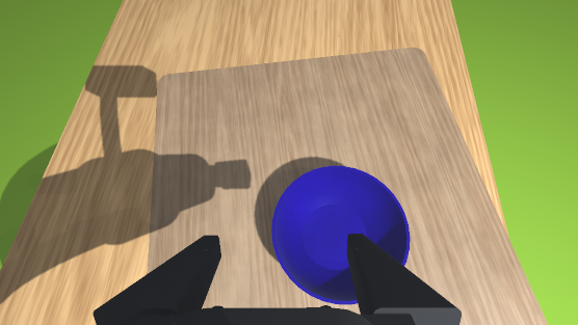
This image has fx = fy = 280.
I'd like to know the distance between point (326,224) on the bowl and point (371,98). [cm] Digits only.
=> 18.8
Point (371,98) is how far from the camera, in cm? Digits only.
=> 38.3
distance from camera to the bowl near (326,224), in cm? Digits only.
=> 30.7
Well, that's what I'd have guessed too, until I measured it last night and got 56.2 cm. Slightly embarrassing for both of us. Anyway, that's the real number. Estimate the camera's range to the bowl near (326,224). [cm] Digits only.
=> 56.2
